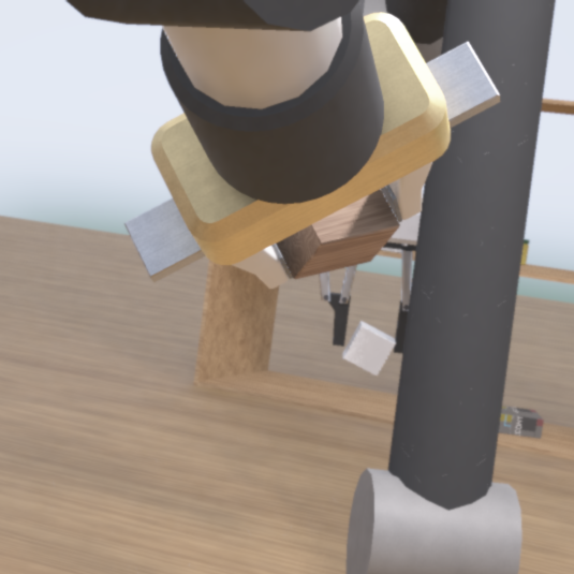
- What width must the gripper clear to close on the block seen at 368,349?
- about 3 centimetres
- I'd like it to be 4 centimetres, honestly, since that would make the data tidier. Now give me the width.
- about 3 centimetres
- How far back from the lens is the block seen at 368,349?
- about 132 centimetres
